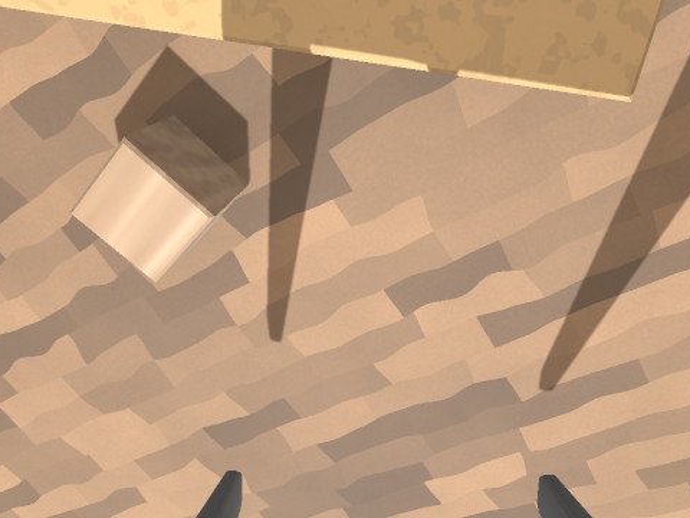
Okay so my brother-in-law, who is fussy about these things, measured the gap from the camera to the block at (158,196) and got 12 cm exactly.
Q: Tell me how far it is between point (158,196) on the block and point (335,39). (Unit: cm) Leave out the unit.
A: 5.3
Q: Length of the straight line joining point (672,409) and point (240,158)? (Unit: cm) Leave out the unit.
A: 13.7
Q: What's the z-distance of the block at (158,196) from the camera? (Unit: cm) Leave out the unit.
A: 12
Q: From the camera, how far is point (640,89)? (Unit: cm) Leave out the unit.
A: 11.6
